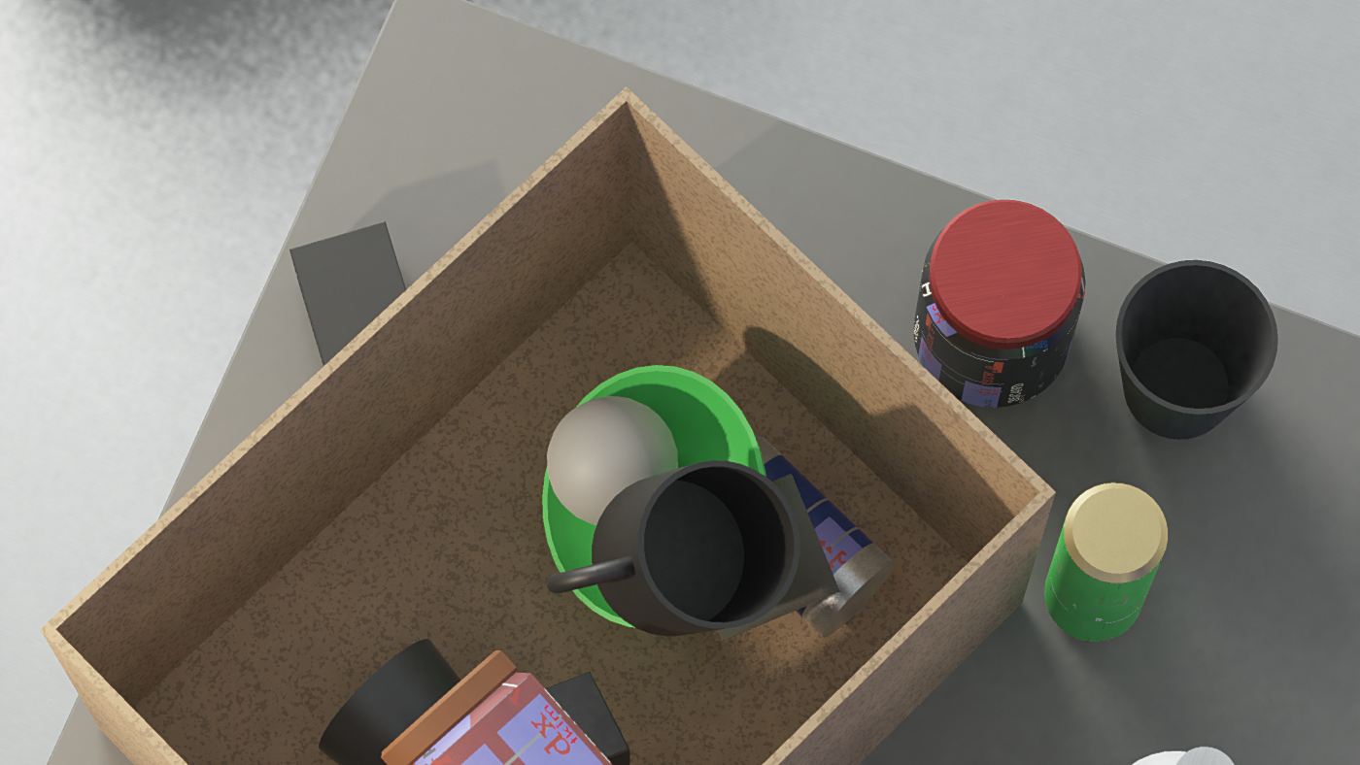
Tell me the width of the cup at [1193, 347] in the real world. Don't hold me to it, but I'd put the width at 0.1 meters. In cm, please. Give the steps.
Distance from the camera ≈ 228.1 cm
Edge pixels: (1125, 398), (1255, 286)
Span in the image = √((1255 - 1125)² + (398 - 286)²) = 172 px
Focal length ≈ 4290 px
True span = distance from the camera × span in the image / focal length = 228.1 × 172 / 4290 = 9.1 cm
